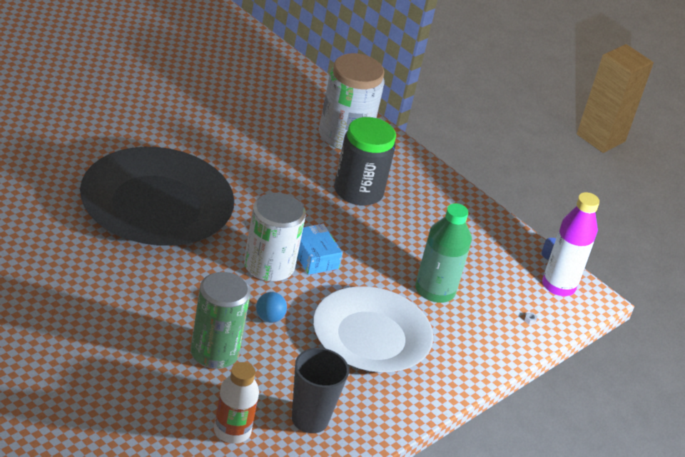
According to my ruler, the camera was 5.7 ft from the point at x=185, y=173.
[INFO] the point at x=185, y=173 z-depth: 5.7 ft
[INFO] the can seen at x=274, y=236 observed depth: 5.2 ft
